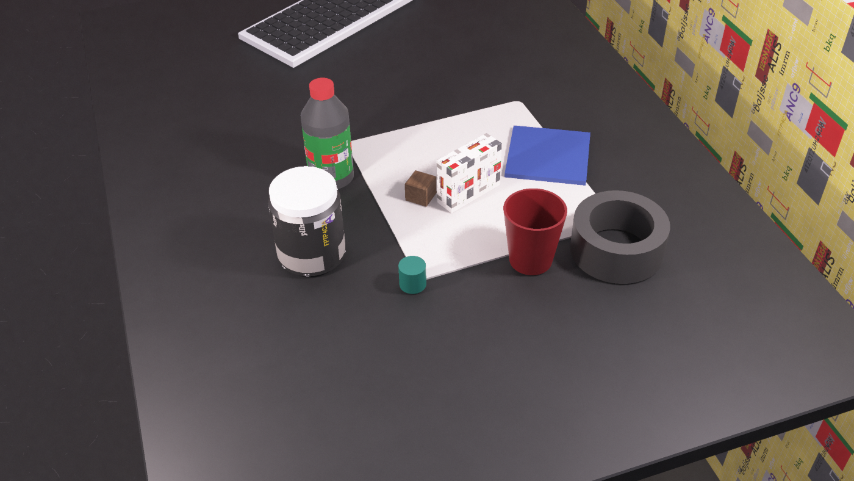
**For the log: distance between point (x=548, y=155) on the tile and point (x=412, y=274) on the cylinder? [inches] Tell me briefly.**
Around 12.1 inches, point to point.

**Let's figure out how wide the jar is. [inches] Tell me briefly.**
Just about 3.1 inches.

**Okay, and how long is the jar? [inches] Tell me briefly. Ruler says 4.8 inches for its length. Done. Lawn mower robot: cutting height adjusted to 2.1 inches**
4.8 inches end to end.

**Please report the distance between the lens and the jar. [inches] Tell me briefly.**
That's 39.2 inches.

